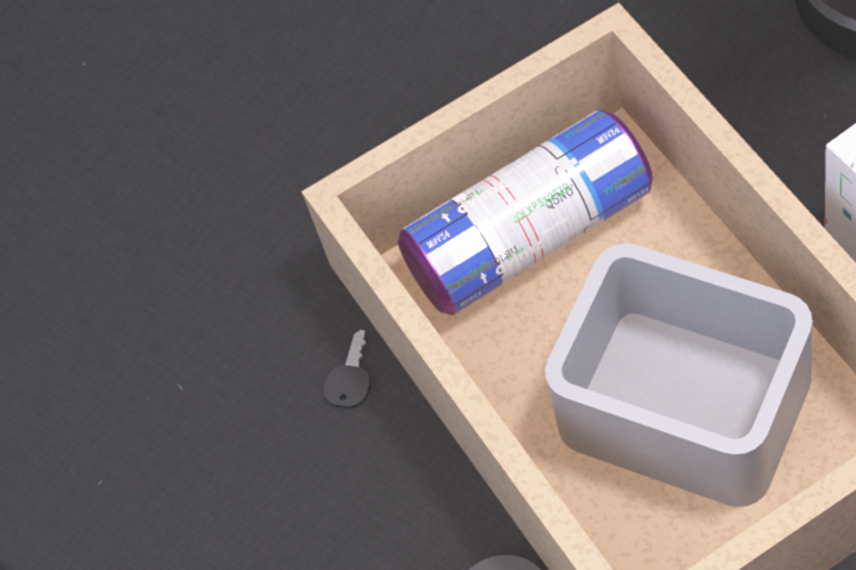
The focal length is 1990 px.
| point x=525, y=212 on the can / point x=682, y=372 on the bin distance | 0.12 m |
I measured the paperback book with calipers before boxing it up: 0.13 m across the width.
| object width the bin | 0.12 m |
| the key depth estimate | 1.05 m |
